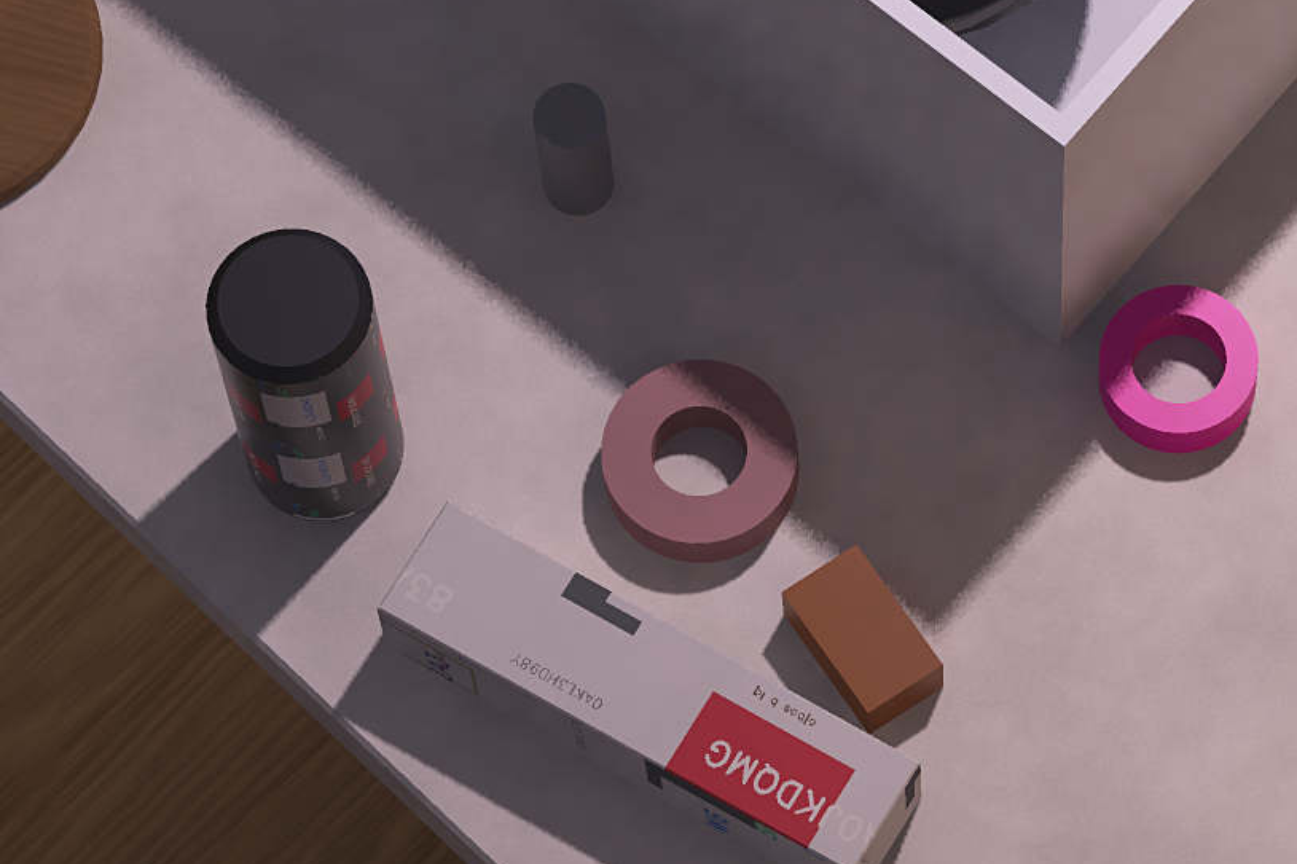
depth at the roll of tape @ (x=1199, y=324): 2.36 metres
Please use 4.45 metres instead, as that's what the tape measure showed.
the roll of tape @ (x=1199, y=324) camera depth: 4.45 metres
